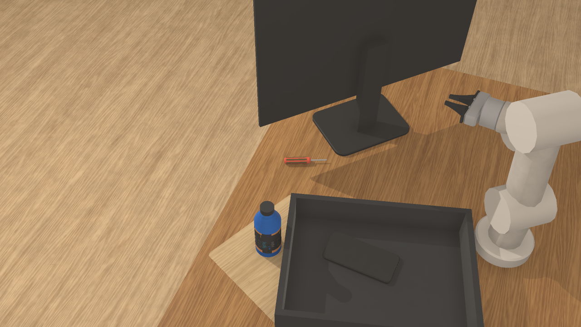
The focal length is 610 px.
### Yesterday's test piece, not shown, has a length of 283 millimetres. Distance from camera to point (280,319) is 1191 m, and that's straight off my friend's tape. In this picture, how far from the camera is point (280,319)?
That 1191 m doesn't fit this picture. I'd estimate 1191 millimetres.

